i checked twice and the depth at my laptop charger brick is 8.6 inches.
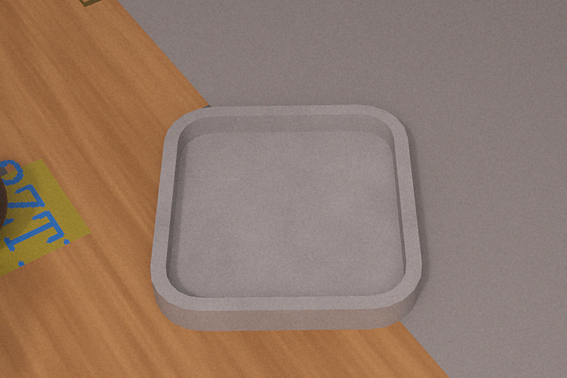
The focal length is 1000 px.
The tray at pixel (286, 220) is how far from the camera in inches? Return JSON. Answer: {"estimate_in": 15.1}
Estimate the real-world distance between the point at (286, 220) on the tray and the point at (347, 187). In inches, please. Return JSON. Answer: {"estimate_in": 1.2}
